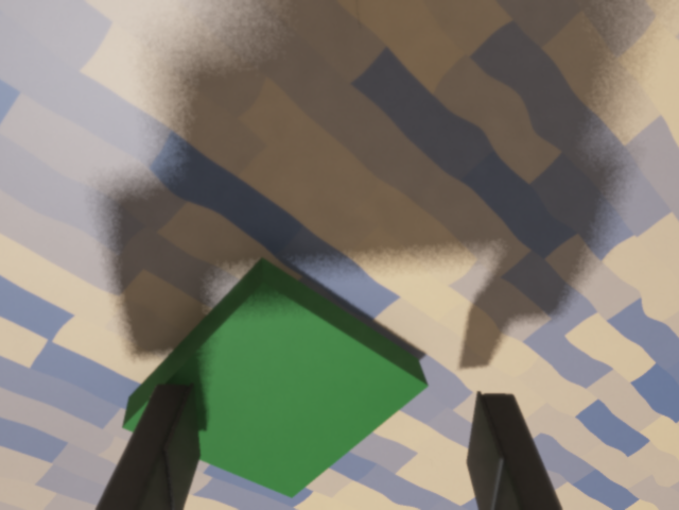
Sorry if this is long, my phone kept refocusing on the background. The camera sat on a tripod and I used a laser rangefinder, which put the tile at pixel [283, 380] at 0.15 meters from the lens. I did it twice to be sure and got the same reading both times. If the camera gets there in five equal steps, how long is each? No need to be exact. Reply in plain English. That would be 0.03 meters.
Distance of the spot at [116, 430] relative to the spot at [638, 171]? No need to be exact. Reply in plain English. Measured in 3D, the distance from the spot at [638, 171] to the spot at [116, 430] is 0.16 meters.
